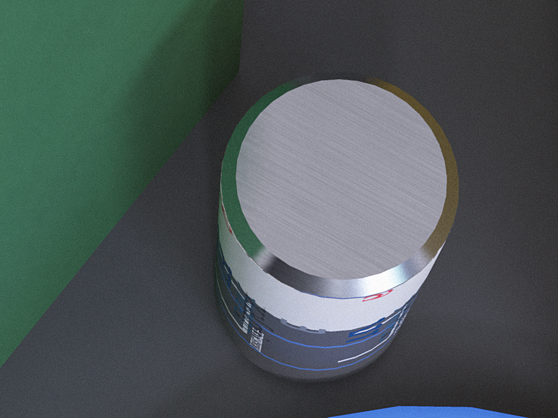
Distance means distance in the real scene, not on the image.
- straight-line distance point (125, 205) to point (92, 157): 77 mm.
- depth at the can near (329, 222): 446 mm.
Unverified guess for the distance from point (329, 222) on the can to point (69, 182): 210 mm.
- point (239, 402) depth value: 554 mm.
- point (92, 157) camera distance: 490 mm.
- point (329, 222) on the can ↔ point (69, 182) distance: 85 mm.
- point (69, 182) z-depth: 485 mm.
